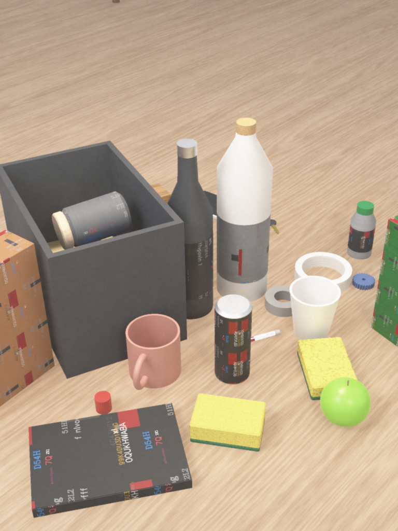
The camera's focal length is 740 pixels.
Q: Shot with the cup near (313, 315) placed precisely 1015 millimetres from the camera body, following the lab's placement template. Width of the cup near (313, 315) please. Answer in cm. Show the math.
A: Distance from the camera ≈ 101.5 cm, as given
Endpoints: (292, 308), (336, 305)
Span in pixels = √((336 - 292)² + (308 - 305)²) = 44 px
Actual span = distance from the camera × span in pixels / focal length = 101.5 × 44 / 740 = 6.0 cm
